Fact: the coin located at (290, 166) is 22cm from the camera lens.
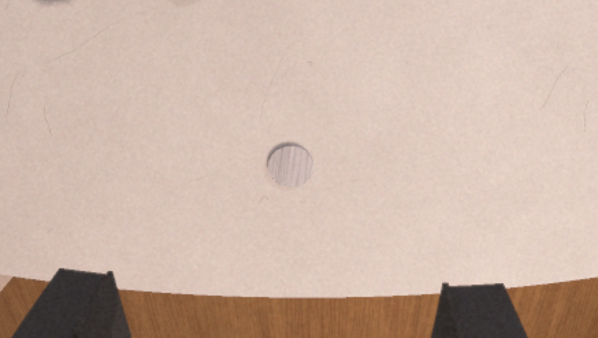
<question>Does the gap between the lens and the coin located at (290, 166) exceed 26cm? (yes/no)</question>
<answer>no</answer>
